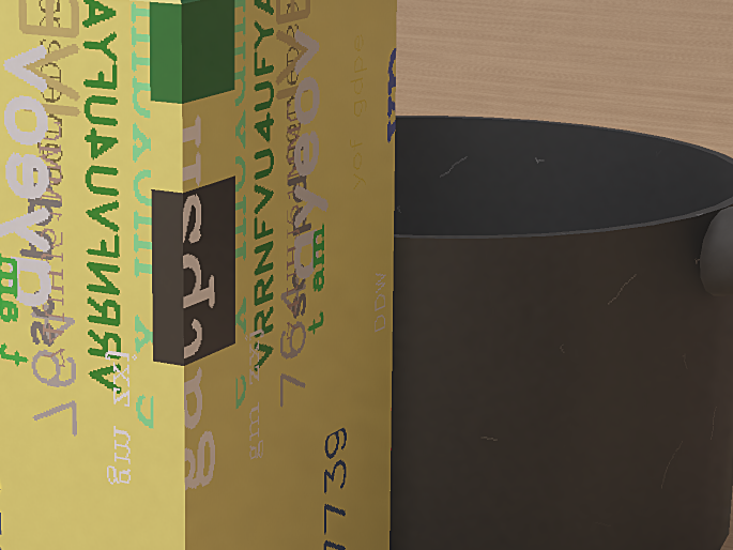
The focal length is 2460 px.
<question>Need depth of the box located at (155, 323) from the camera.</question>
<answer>That's 49.2 centimetres.</answer>
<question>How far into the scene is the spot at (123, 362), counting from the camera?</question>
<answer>Depth: 49.8 centimetres.</answer>
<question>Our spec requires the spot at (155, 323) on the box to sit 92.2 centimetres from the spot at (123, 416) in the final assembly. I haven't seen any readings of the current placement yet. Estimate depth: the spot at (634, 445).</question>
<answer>The spot at (634, 445) sits about 60.5 centimetres away.</answer>
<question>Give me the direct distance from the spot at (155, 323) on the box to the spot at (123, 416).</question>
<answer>They're about 2.2 centimetres apart.</answer>
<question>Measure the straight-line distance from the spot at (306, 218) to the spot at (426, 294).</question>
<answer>approx 5.9 centimetres</answer>
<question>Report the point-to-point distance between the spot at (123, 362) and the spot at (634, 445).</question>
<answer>I get 15.9 centimetres.</answer>
